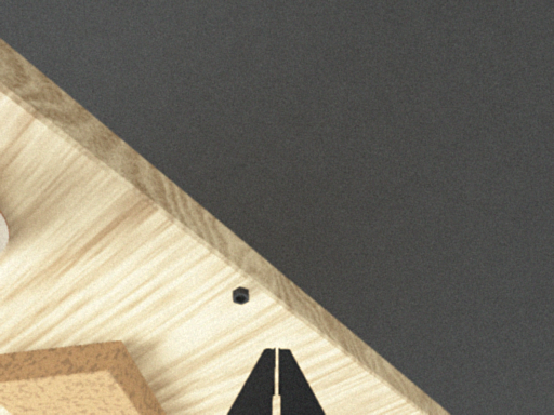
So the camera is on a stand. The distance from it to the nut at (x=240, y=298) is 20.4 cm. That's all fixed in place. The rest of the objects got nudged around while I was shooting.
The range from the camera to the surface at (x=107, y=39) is 72.1 cm.
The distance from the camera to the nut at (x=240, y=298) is 20.4 cm.
